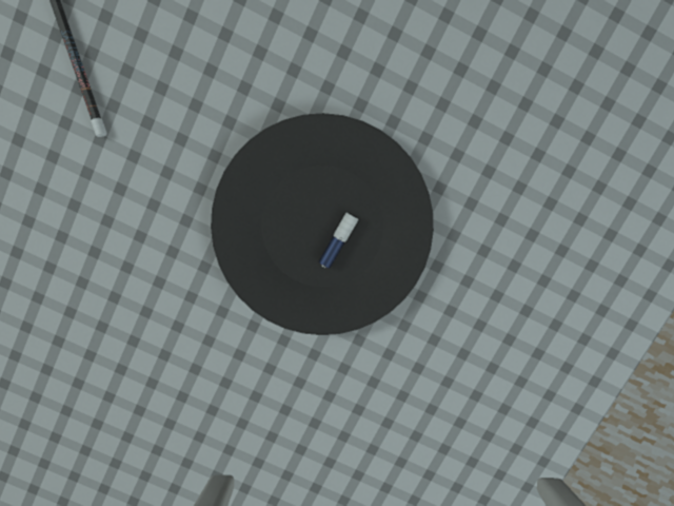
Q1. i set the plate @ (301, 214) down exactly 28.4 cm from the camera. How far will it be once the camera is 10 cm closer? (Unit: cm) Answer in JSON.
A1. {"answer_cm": 18.4}

